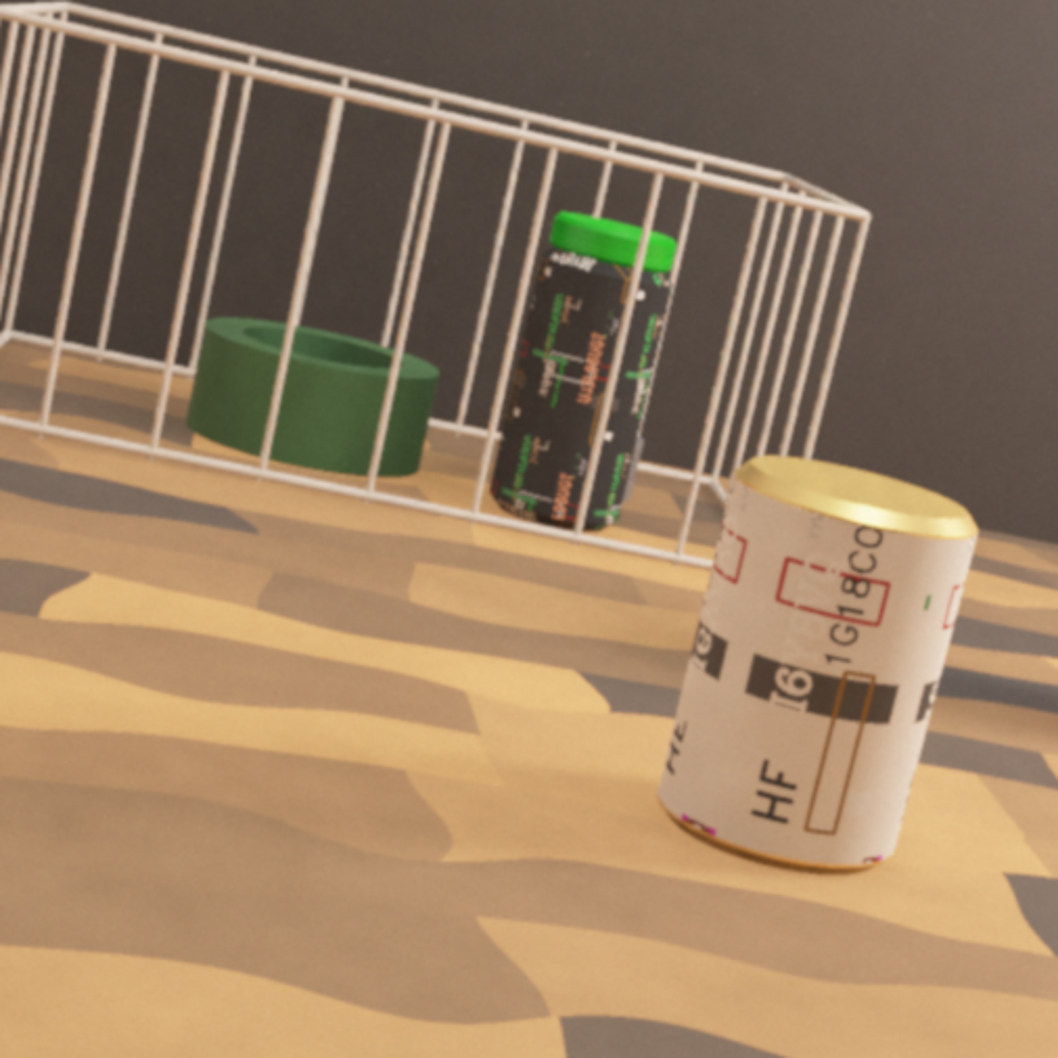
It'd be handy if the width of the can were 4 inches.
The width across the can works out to 2.9 inches.
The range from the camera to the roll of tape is 43.4 inches.
